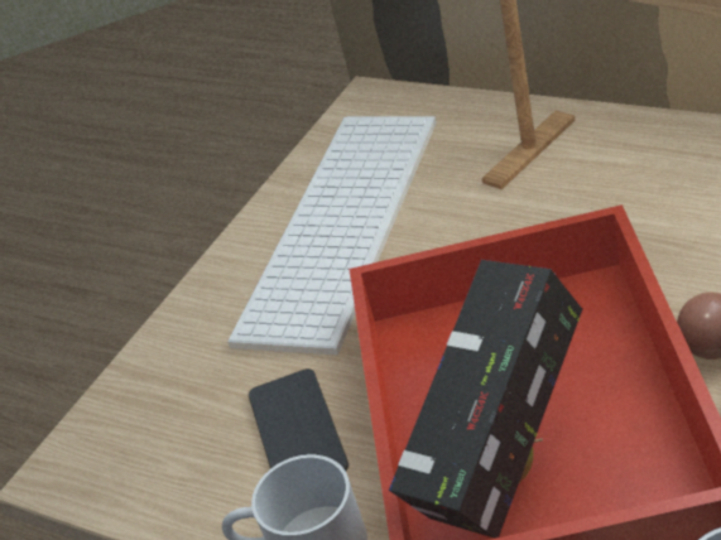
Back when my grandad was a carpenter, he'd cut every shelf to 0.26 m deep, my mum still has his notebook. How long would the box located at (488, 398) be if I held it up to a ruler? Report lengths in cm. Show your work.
Distance from the camera ≈ 100.4 cm
Opposite edges: (440, 521), (534, 267)
Span in the image = √((534 - 440)² + (521 - 267)²) = 271 px
Focal length ≈ 1170 px
Real span = distance from the camera · span in the image / focal length = 100.4 · 271 / 1170 = 23.3 cm
